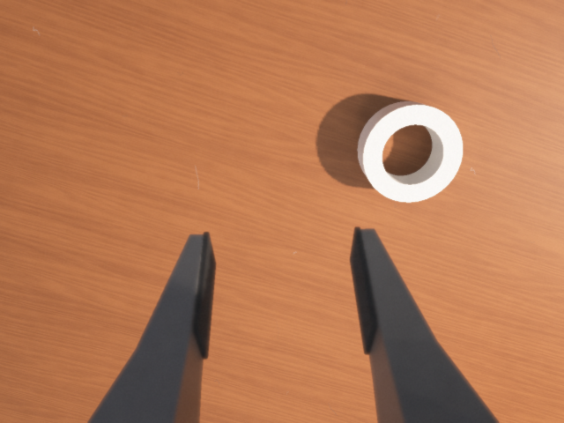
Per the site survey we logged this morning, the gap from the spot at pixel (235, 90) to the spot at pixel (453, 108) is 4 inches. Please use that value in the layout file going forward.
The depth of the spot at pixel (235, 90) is 8 inches.
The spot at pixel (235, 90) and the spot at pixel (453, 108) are 4 inches apart.
